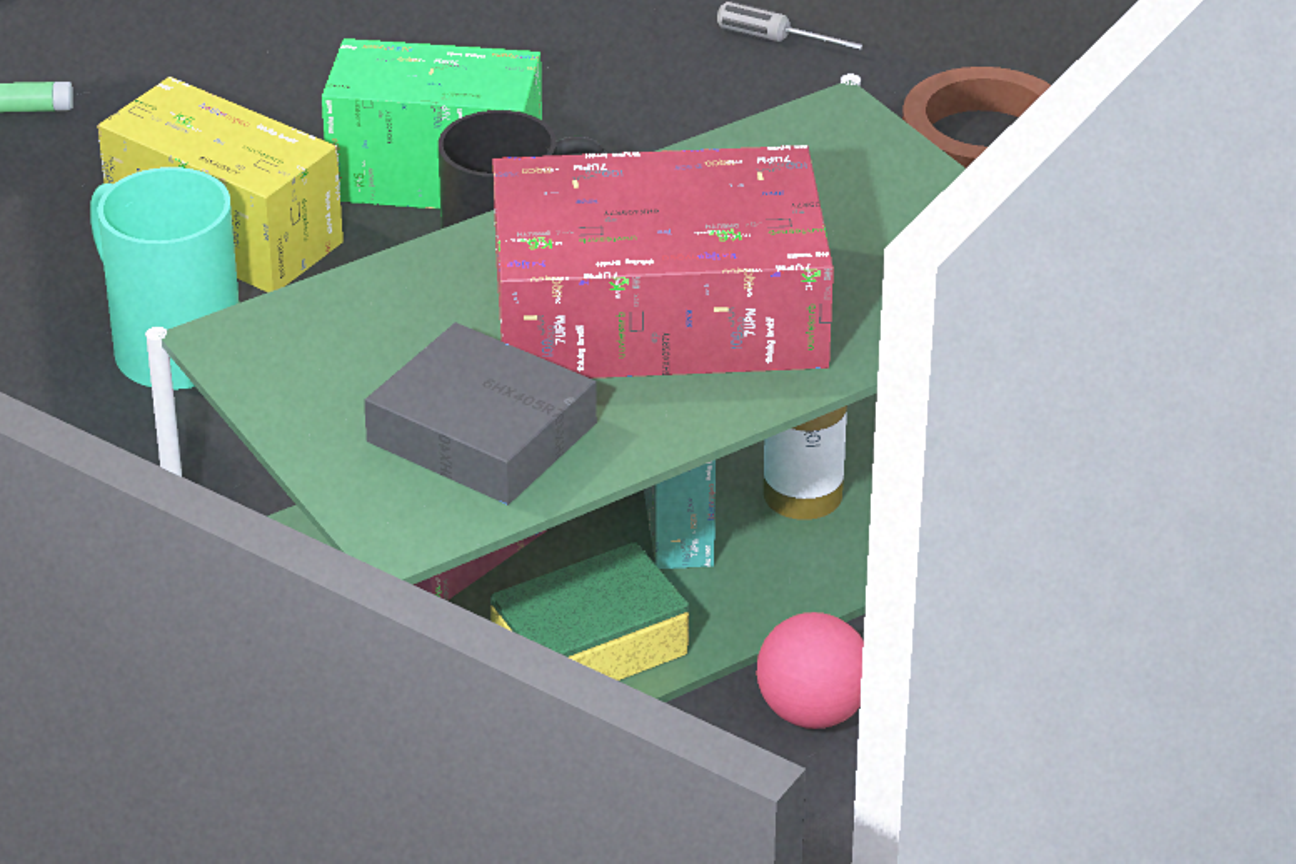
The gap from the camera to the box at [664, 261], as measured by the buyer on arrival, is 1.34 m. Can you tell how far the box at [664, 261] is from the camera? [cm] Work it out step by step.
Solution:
Distance ≈ 134.0 cm (your figure)
Answer: 134.0 cm
